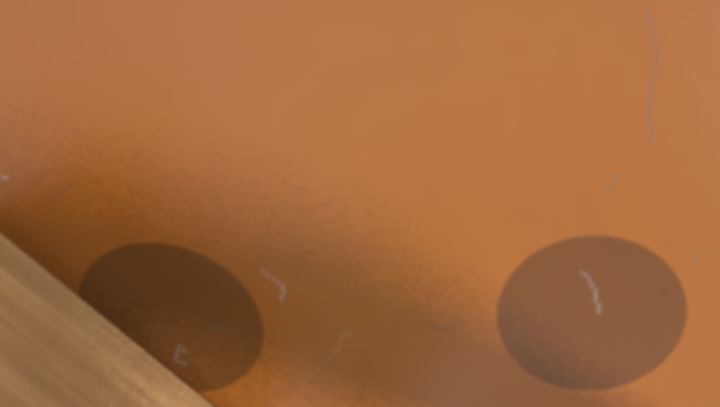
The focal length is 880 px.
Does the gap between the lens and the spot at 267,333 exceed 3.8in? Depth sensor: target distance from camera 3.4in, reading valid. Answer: No
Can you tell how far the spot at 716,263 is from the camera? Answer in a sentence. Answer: It's 2.9in away.
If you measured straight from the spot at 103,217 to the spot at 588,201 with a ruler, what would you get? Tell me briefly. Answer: Straight line: 1.7in.
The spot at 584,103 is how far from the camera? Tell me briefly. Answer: 2.8in.
